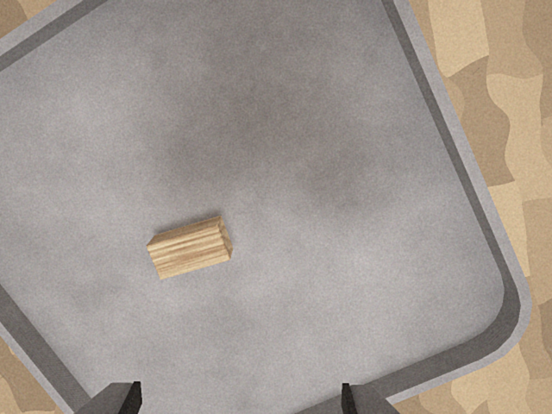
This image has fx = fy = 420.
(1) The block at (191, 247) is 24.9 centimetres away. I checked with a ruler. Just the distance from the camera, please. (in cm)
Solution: 24.9 cm
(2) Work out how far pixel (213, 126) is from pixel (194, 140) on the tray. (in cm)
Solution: 1.4 cm
